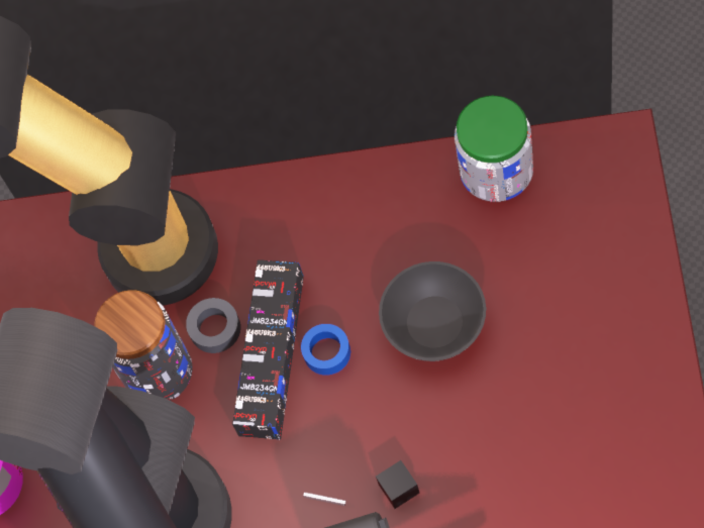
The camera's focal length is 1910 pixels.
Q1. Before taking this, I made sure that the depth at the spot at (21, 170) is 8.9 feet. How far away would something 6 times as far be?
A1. 53.4 feet

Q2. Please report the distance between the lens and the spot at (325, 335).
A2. 6.4 feet

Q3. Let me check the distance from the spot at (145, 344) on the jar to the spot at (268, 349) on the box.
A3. 0.5 feet

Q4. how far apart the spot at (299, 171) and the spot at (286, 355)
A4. 0.7 feet

